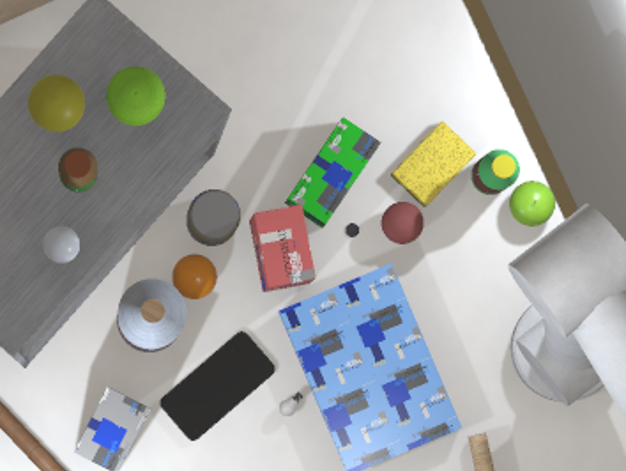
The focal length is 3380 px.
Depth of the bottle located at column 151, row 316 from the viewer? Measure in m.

~4.24 m

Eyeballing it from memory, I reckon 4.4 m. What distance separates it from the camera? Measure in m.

~4.24 m

